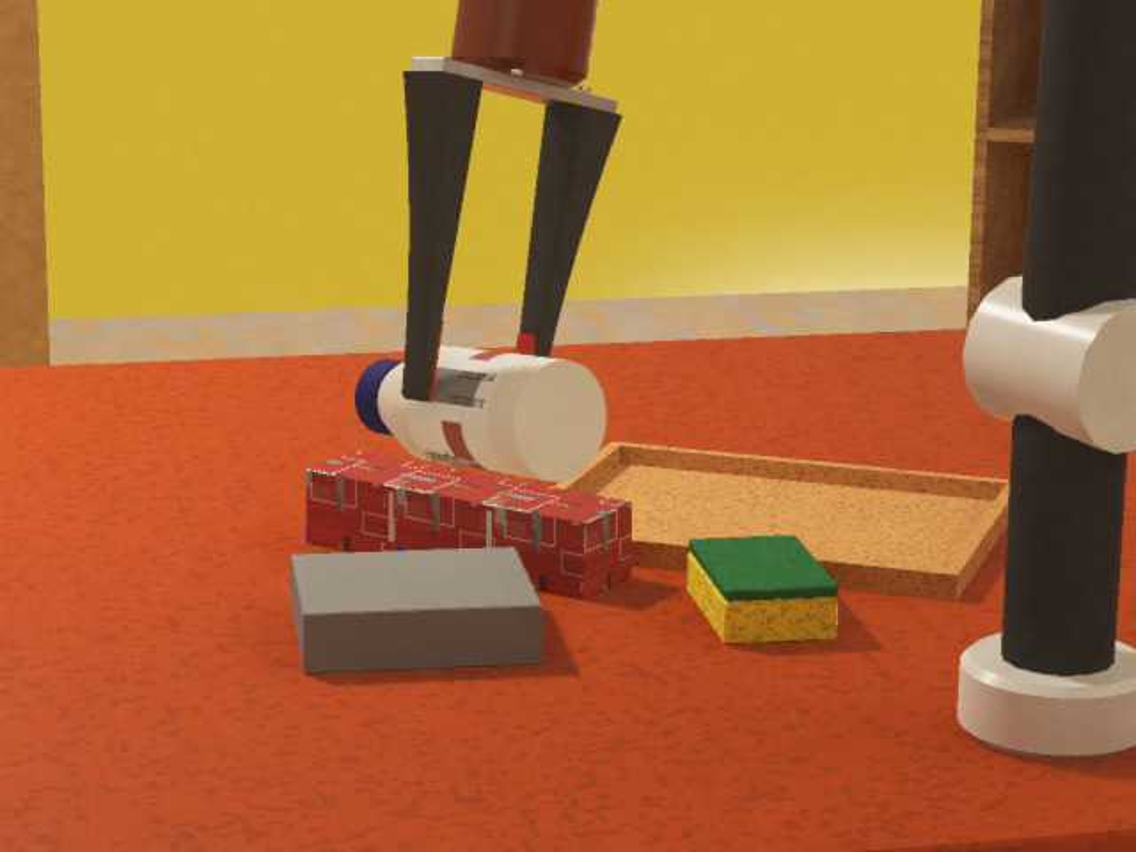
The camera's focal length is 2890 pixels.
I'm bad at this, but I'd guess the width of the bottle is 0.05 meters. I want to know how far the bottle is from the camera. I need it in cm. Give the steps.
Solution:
Real size ~ 4.4 cm
Edges: (473, 467), (487, 351)
Apparent size = sqrt((487 - 473)**2 + (467 - 351)**2) = 117 px
Depth = focal length * real size / apparent size = 2890 * 4.4 / 117 = 108.7 cm
